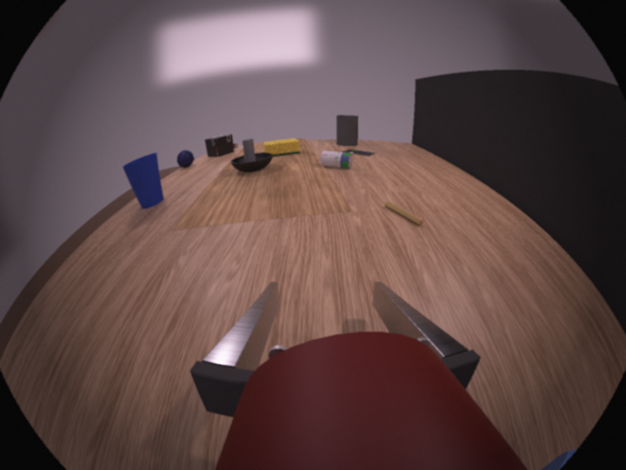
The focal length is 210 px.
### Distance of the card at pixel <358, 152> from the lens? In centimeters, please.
55.8 centimeters

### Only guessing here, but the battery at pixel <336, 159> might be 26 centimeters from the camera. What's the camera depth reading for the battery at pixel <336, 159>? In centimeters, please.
40.9 centimeters

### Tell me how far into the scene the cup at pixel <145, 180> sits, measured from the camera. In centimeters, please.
29 centimeters

